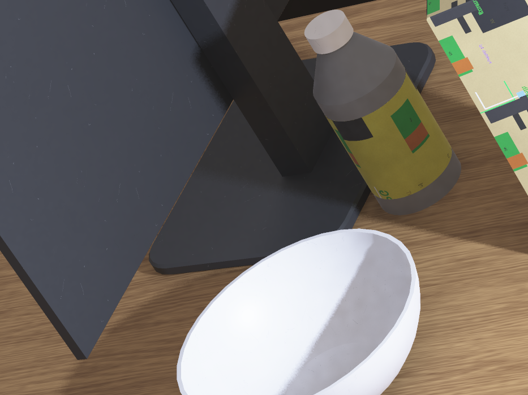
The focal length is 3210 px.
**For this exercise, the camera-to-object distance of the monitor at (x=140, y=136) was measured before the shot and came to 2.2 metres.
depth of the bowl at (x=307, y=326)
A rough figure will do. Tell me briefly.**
2.2 metres from the camera.

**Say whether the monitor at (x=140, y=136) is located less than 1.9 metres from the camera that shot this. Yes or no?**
No.

